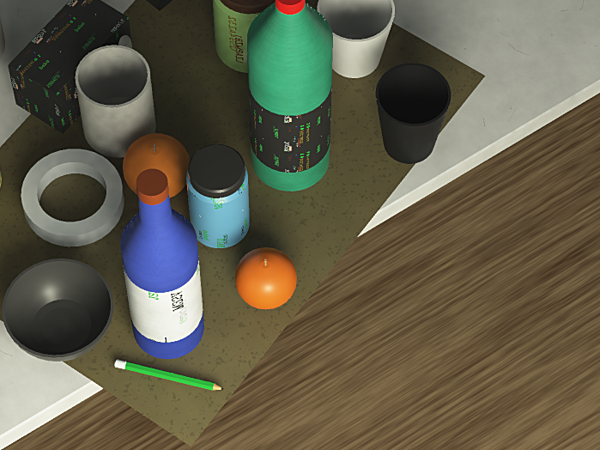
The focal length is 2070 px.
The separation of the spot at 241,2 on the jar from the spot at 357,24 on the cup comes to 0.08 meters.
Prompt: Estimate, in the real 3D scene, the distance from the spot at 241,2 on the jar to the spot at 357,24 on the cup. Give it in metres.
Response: Straight line: 0.08 metres.

